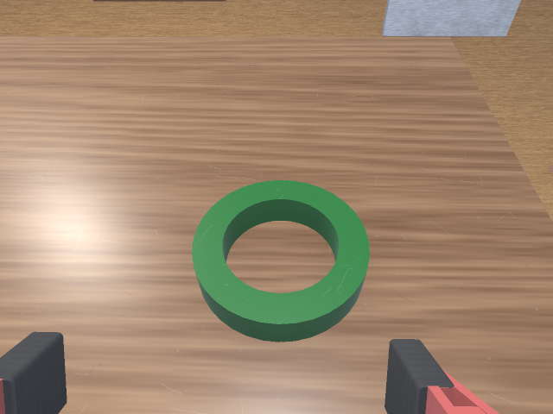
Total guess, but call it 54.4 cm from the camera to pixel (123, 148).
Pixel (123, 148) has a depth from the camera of 36.5 cm.
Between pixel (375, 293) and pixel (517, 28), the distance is 238.2 cm.
